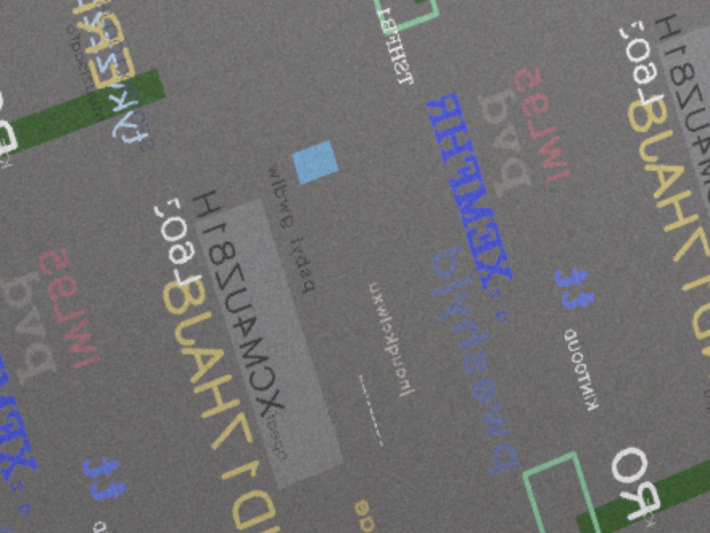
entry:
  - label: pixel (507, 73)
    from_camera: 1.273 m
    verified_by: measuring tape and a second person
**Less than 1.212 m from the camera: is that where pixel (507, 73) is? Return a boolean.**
False

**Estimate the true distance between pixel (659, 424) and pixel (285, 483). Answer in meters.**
0.082 m.

